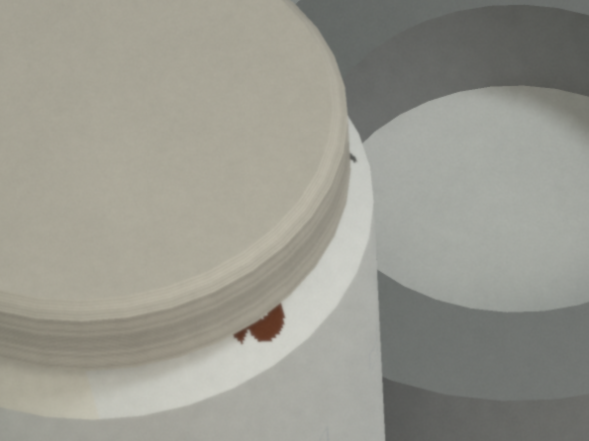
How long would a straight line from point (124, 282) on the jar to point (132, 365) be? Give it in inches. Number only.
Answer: 0.5
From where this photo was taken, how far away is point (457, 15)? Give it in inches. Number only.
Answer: 24.2
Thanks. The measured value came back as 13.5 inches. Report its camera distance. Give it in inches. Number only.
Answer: 13.5
